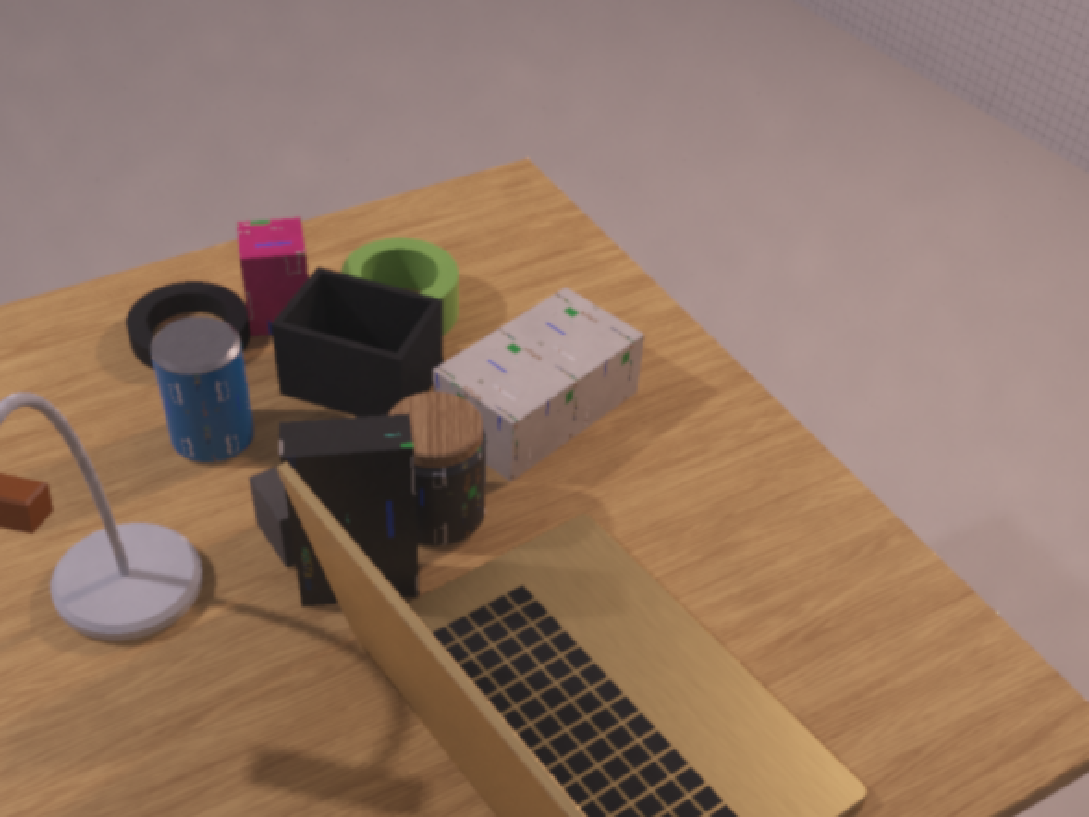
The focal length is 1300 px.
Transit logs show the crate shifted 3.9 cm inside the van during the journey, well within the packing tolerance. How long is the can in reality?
Around 12.3 cm
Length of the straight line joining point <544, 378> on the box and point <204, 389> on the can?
Around 28.9 cm
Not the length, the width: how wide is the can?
Around 7.2 cm
